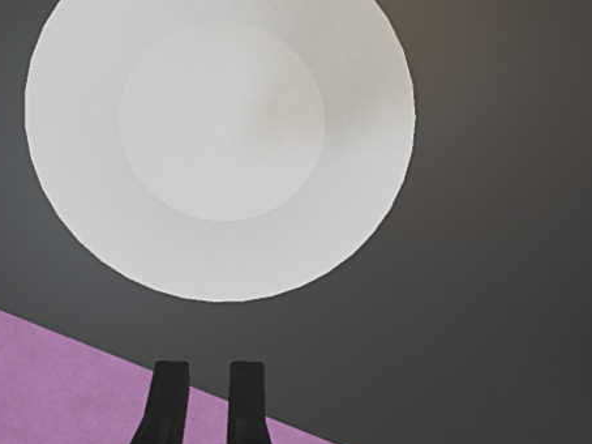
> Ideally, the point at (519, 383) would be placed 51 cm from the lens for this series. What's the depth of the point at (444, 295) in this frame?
About 28.2 cm.
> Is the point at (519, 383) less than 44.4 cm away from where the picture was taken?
Yes
